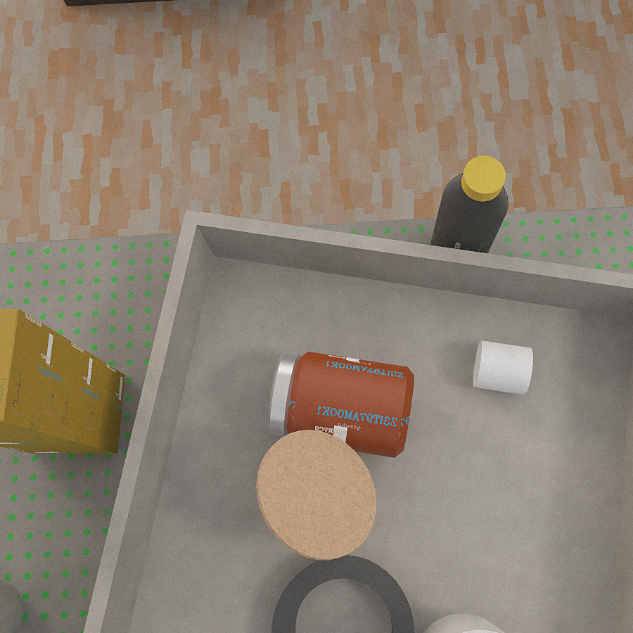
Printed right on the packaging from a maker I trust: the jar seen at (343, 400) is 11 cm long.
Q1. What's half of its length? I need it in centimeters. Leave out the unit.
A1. 5.5

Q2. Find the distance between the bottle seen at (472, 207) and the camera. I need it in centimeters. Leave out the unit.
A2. 55.3

